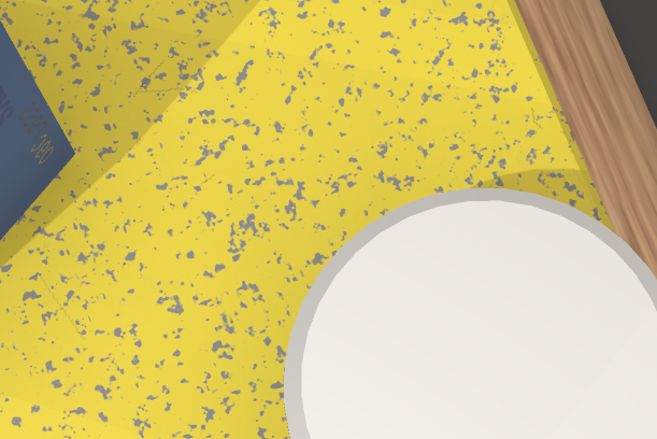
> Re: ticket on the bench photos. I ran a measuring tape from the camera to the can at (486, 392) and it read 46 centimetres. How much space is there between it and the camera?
46 centimetres, going by the figure you gave.
